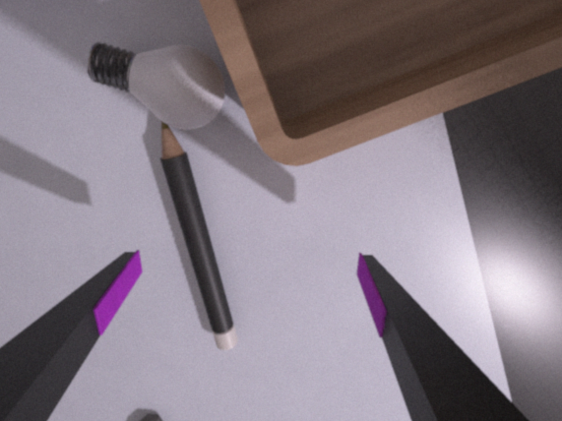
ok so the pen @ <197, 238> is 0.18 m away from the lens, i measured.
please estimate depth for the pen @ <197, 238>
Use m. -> 0.18 m
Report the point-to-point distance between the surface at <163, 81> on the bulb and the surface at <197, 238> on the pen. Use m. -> approximately 0.077 m
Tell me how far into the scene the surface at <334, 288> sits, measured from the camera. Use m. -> approximately 0.208 m
